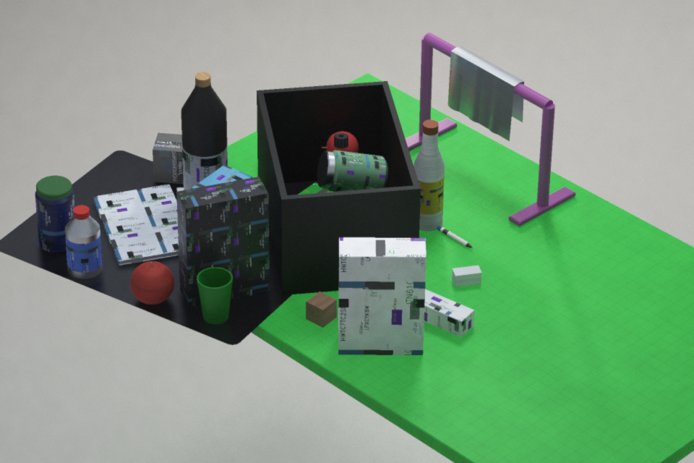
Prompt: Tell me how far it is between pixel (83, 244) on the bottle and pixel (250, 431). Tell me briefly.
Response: That's roughly 4 feet.

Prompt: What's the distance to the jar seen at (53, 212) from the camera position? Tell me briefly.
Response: Its depth is about 15.8 feet.

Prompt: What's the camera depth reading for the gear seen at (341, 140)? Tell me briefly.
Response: 16.1 feet, roughly.

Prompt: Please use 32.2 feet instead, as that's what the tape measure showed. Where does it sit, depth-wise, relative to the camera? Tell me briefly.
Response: 32.2 feet from the camera.

